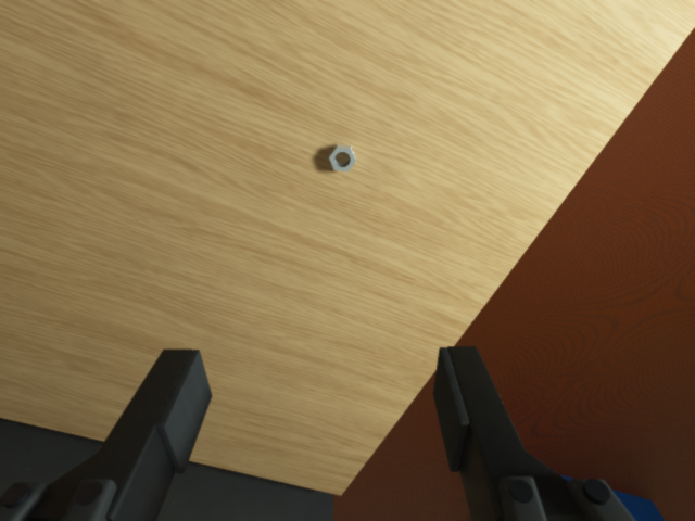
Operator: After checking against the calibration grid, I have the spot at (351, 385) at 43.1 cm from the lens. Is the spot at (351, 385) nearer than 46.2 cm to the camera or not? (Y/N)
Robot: Y
